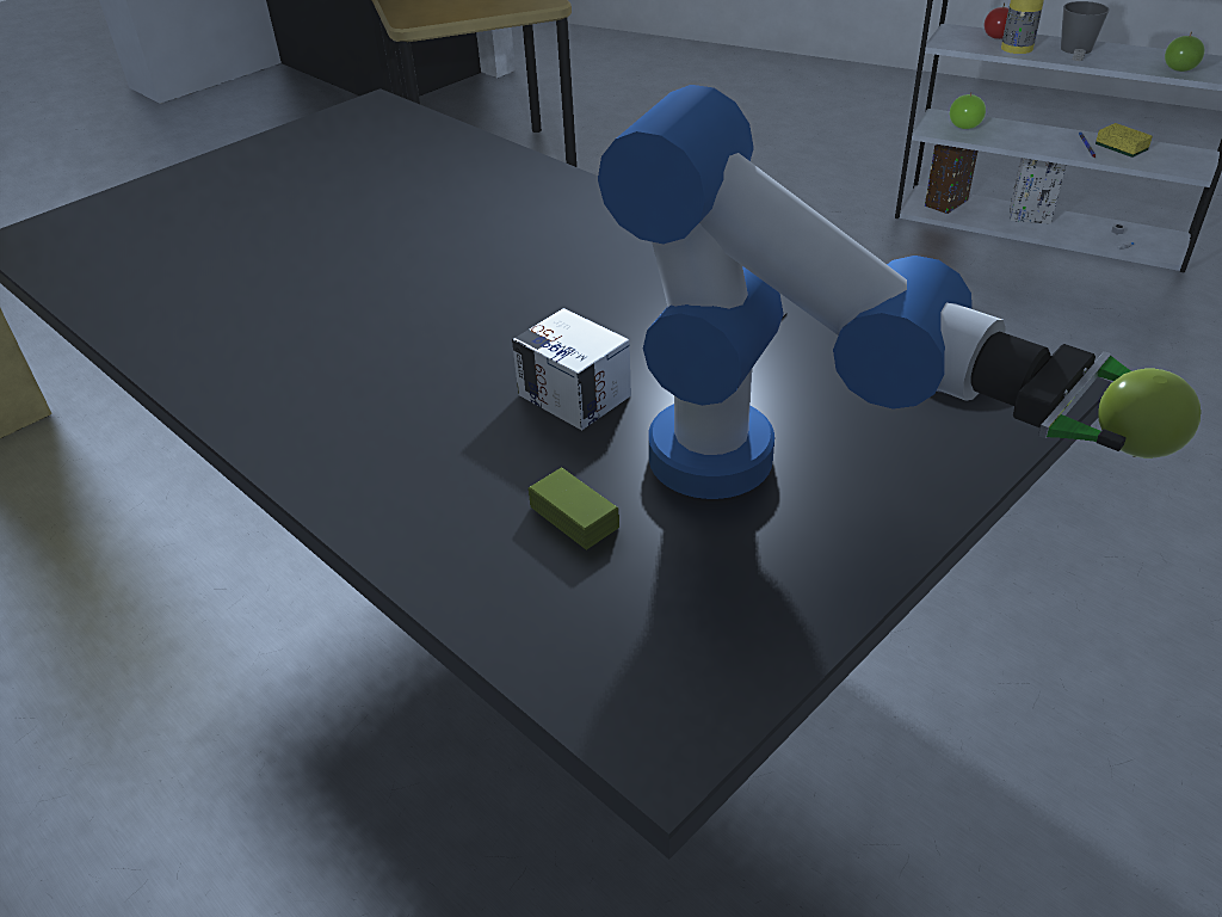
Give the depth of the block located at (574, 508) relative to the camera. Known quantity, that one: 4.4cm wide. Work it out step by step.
Real size ~ 4.4 cm (given)
Endpoints: (558, 527), (588, 487)
Size in pixels = sqrt((588 - 558)**2 + (527 - 487)**2) = 50 px
Focal length ~ 1050 px
Depth = focal length * real size / size in pixels = 1050 * 4.4 / 50 = 92.4 cm
